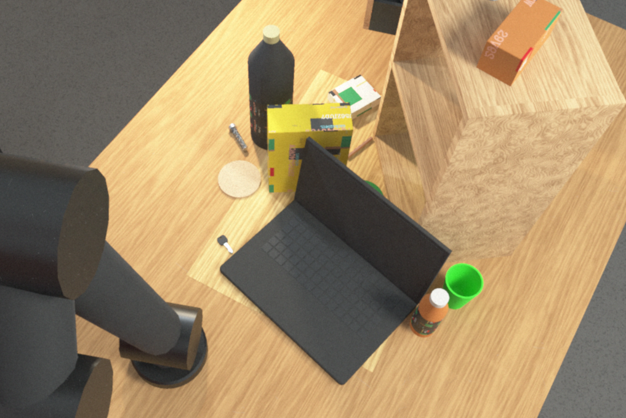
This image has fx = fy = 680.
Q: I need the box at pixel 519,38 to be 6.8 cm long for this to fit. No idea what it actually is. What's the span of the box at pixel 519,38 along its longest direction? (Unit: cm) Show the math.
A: Depth: about 90.4 cm
Edges: (490, 74), (546, 1)
Apparent size = sqrt((546 - 490)^2 + (74 - 1)^2) = 92 px
True size = depth * apparent size / focal length = 90.4 * 92 / 680 = 12.2 cm
